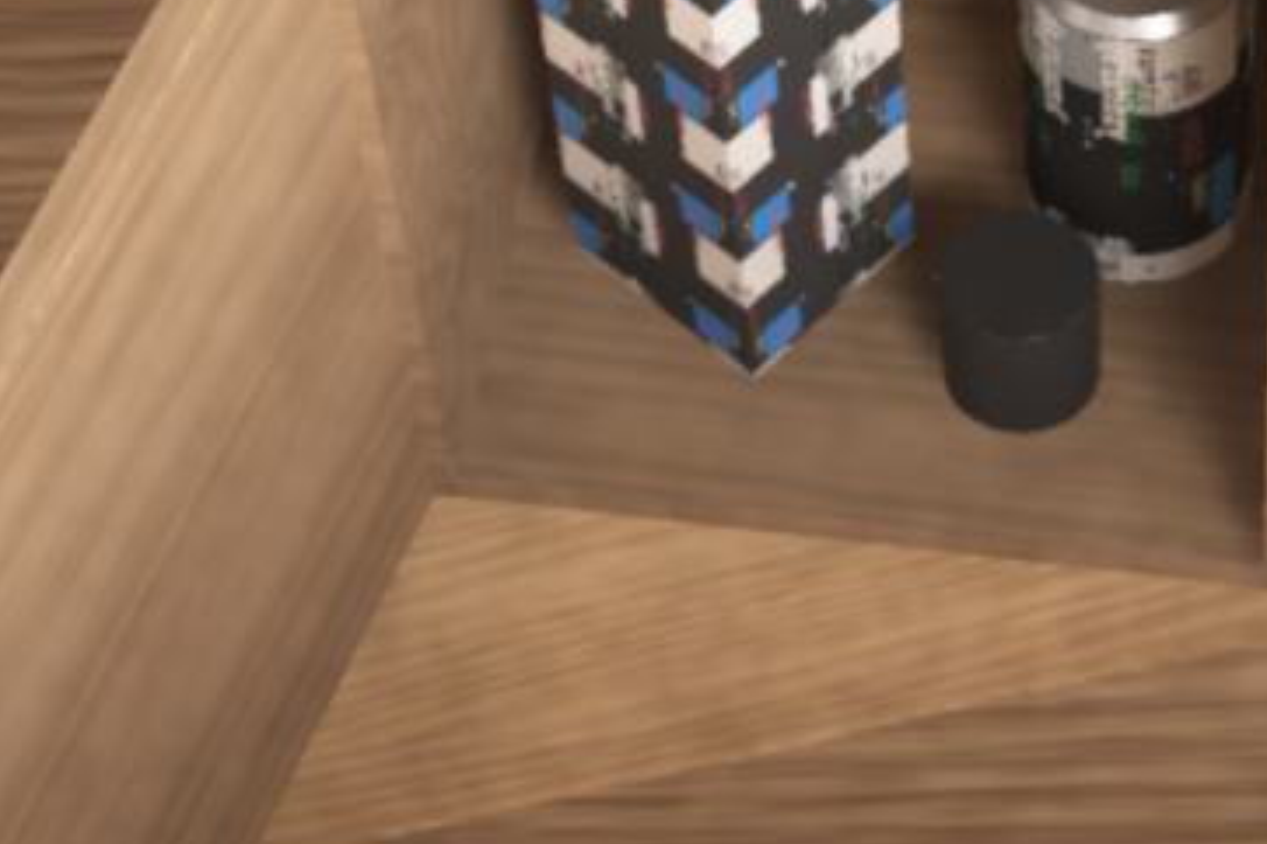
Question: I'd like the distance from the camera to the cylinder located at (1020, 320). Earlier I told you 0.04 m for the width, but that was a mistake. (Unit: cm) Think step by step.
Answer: Real span ≈ 4.3 cm
Edges: (943, 325), (1097, 318)
Span in the image = √((1097 − 943)² + (325 − 318)²) = 154 px
Focal length ≈ 4950 px
Distance from the camera = focal length × real span / span in the image = 4950 × 4.3 / 154 = 138.2 cm
